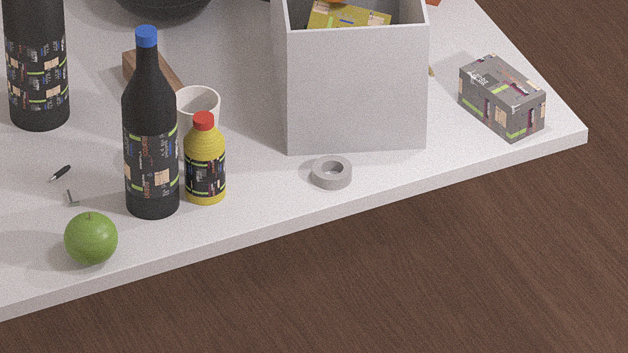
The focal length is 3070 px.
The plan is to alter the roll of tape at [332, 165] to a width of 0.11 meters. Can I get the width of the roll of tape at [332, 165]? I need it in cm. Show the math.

Distance ≈ 433.9 cm
Edge pixels: (312, 172), (352, 172)
Apparent size = 352 - 312 = 40 px
Actual size = distance × apparent size / focal length = 433.9 × 40 / 3070 = 5.7 cm
